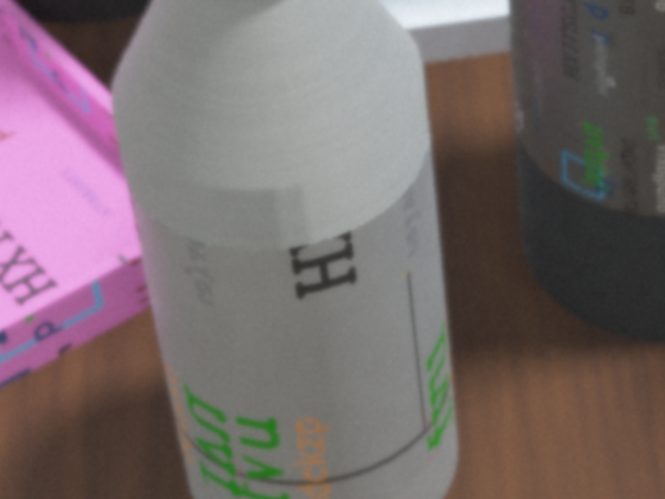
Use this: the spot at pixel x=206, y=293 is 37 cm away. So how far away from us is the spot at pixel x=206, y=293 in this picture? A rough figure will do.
37 cm
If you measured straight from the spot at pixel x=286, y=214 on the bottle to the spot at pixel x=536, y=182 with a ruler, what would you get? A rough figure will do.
9 cm
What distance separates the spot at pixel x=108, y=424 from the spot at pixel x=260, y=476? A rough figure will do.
5 cm
